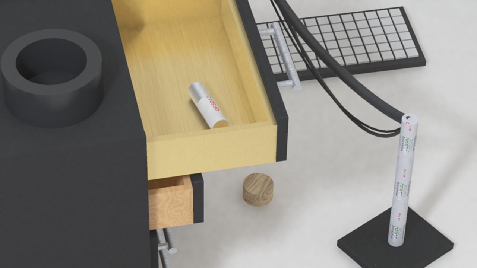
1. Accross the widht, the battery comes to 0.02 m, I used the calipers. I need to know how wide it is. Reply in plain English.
Edge to edge, the battery spans 0.02 m.
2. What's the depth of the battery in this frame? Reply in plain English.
The depth of the battery is 1.79 m.
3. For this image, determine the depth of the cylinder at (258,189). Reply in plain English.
Measured from the camera, the cylinder at (258,189) is 2.15 m away.
